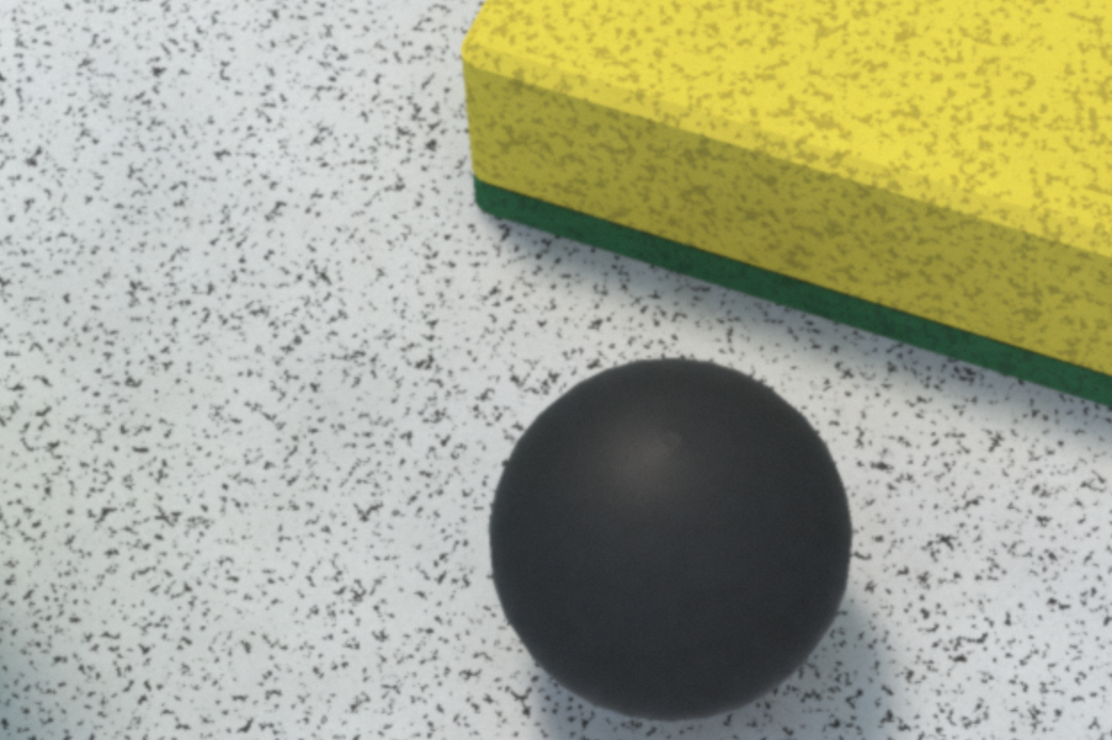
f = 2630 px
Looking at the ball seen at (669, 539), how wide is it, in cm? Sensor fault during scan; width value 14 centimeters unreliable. 4.1 cm.
